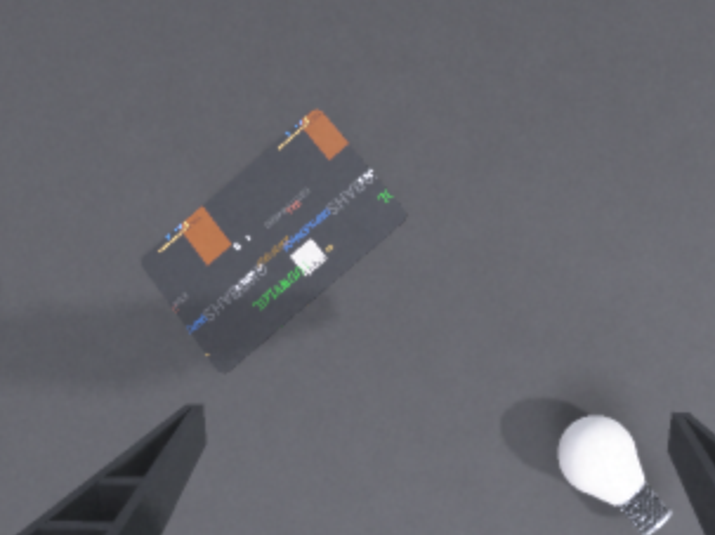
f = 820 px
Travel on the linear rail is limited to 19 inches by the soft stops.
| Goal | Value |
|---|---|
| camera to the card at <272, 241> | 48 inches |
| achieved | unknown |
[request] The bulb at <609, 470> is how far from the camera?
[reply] 9.1 inches
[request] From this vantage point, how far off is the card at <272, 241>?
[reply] 11.5 inches
